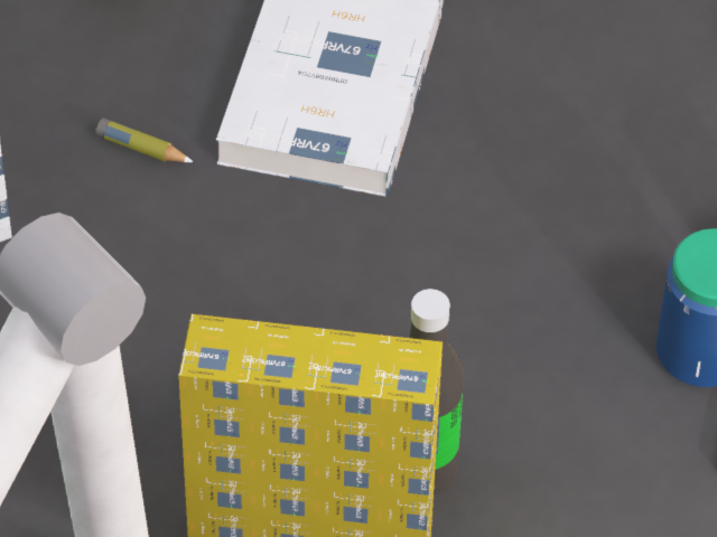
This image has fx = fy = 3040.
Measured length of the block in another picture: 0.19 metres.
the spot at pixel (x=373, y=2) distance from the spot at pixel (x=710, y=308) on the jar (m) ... 0.51
